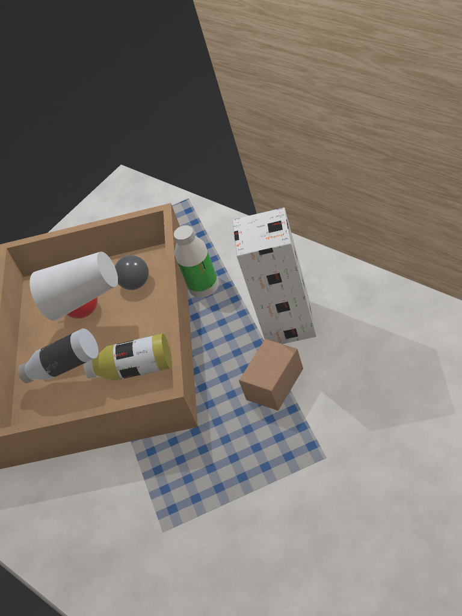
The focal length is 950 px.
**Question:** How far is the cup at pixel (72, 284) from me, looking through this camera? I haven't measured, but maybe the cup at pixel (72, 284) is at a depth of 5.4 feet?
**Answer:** About 4.6 feet.

